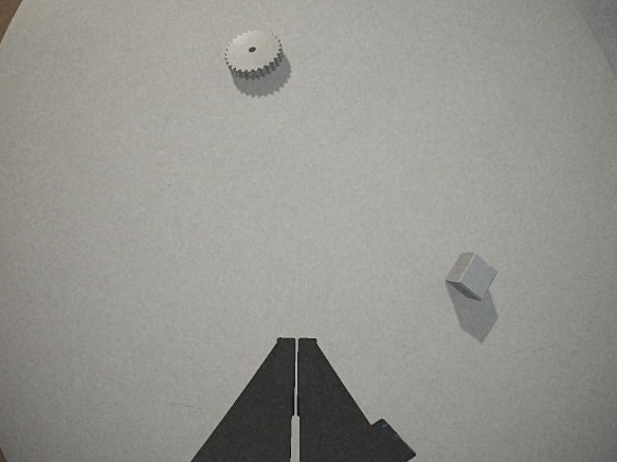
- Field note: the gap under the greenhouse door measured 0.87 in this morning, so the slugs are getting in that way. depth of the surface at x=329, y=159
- About 8.1 in
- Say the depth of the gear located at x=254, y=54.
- About 8 in
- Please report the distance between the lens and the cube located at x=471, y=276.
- About 6.7 in
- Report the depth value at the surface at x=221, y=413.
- About 7.6 in
